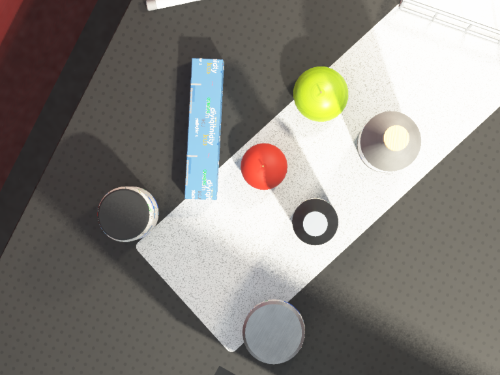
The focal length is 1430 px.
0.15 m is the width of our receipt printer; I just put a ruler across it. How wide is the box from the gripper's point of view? Looks like 0.04 m.
